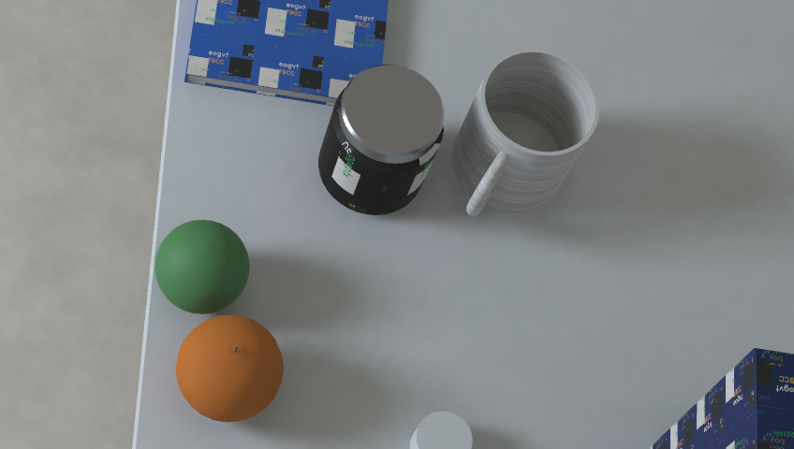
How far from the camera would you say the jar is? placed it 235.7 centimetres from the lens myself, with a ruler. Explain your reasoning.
Depth = 235.7 cm (given)
Answer: 235.7 cm
